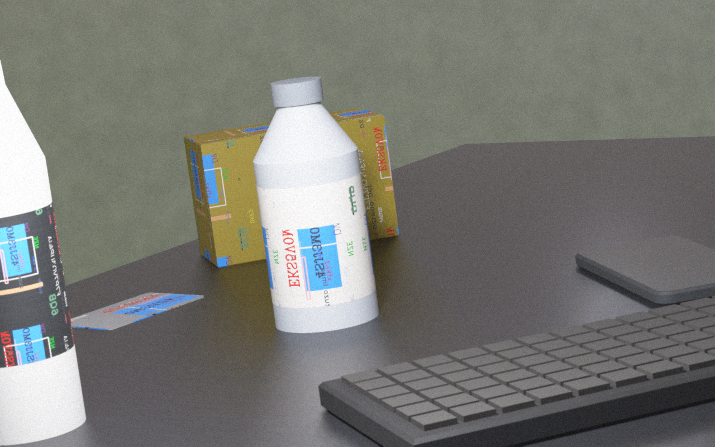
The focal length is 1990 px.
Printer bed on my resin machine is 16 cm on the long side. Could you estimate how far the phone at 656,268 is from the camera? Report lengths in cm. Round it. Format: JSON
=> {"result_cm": 117}
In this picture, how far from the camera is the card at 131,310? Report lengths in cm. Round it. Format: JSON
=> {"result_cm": 128}
